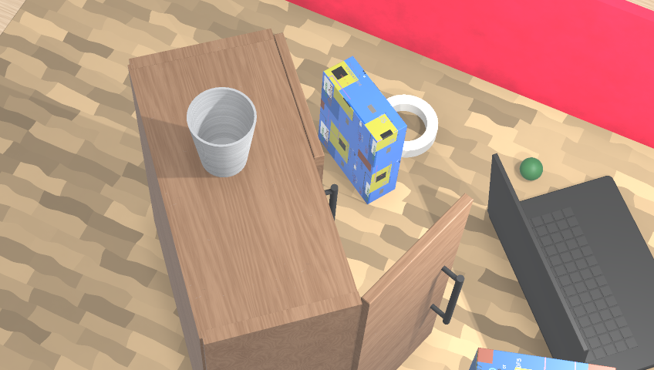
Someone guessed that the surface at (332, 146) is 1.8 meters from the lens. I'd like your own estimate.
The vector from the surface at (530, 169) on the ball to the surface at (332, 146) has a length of 0.3 meters.
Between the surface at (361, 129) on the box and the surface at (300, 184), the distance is 0.4 meters.
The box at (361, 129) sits 2 meters from the camera.
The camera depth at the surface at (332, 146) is 2.1 meters.
